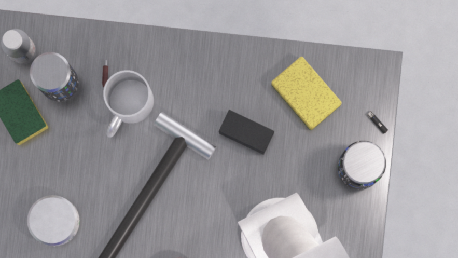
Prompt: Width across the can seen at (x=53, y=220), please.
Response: 0.09 m.

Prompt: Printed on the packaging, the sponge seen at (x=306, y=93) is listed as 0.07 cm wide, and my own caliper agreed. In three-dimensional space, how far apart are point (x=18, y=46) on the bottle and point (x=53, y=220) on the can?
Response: 0.29 m.

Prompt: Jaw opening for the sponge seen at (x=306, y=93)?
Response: That 0.07 cm doesn't fit this picture. I'd estimate 0.07 m.

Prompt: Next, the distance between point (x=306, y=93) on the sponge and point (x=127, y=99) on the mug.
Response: 0.31 m.

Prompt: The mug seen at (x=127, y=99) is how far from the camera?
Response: 2.46 m.

